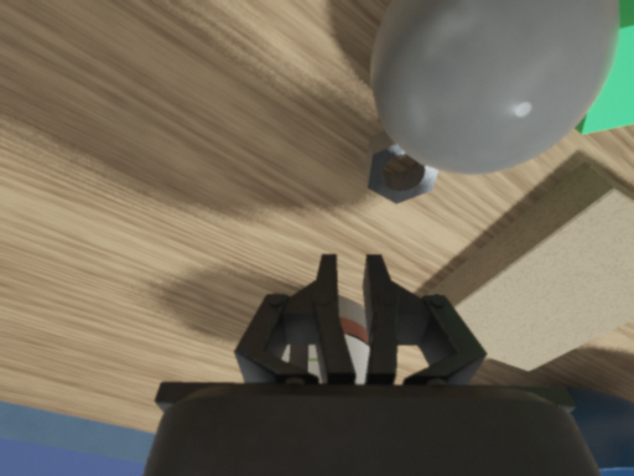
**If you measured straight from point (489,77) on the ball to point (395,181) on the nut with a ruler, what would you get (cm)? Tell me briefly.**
Roughly 7.4 cm.

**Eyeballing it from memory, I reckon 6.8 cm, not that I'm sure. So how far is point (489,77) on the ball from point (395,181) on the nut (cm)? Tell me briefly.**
Close to 7.4 cm.

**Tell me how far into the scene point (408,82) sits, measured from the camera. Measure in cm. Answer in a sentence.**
It's 7.8 cm away.

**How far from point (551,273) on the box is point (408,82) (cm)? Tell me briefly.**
Around 12.8 cm, point to point.

